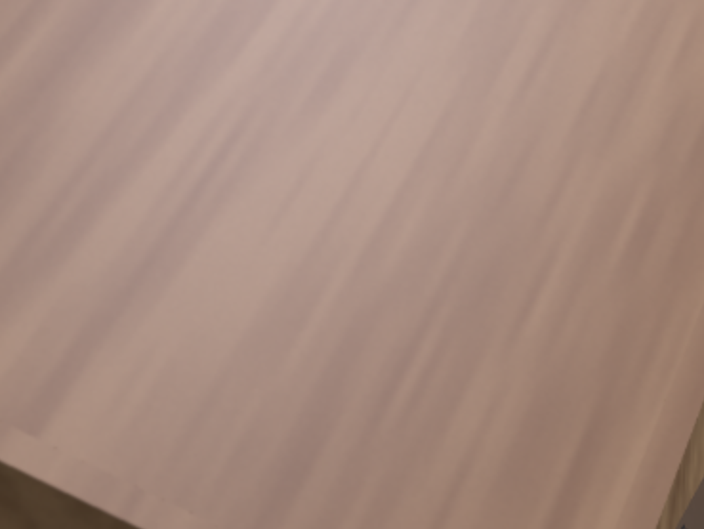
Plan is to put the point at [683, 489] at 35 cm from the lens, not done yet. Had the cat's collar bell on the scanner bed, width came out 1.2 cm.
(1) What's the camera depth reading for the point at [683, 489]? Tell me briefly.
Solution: It's 74.5 cm away.
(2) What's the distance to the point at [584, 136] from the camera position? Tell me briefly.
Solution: It's 38.3 cm away.
